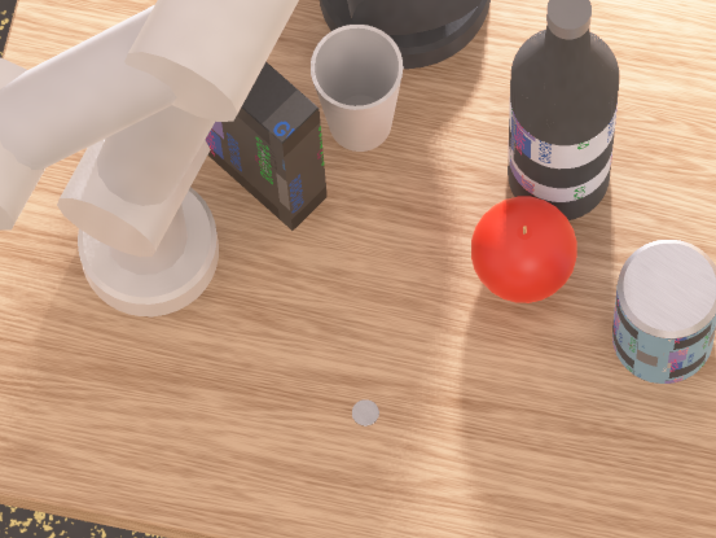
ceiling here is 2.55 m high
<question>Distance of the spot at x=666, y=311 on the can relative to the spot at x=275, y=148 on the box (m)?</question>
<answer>0.3</answer>
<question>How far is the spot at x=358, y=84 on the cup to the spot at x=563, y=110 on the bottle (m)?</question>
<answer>0.25</answer>
